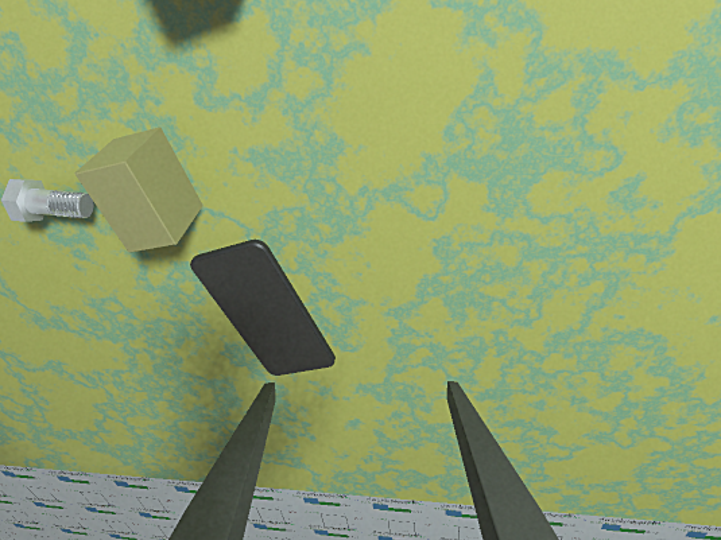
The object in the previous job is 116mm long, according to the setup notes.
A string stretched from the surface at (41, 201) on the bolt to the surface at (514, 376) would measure 420mm.
